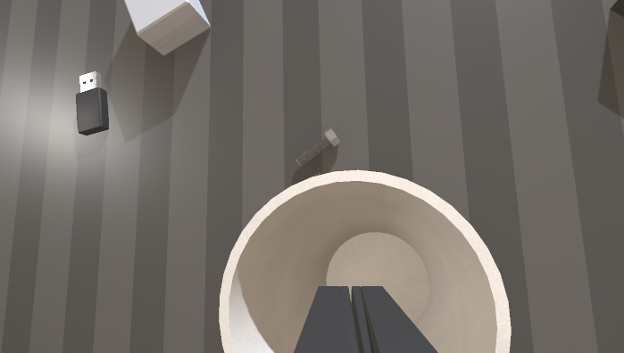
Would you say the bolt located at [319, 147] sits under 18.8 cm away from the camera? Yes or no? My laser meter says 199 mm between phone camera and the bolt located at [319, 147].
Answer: no
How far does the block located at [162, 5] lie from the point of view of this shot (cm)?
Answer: 21.1 cm
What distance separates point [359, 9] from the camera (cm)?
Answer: 21.3 cm
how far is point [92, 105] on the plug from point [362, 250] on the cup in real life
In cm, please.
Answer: 18.1 cm
